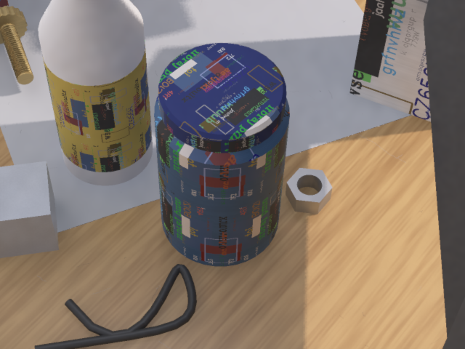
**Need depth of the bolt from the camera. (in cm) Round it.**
68 cm.

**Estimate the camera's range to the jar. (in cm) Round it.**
51 cm.

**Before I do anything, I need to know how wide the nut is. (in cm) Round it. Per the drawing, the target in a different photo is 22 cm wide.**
3 cm.

